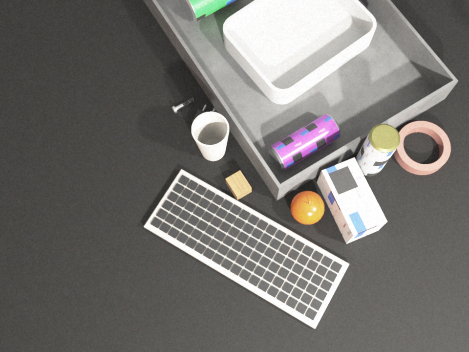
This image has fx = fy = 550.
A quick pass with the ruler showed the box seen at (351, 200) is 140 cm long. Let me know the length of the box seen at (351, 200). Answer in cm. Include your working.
140 cm can't be right, so I'll go by the picture.
Distance ≈ 98.3 cm
Edge pixels: (334, 165), (367, 234)
Span in the image = √((367 − 334)² + (234 − 165)²) = 76 px
Real span = distance × span in the image / focal length = 98.3 × 76 / 550 = 13.6 cm
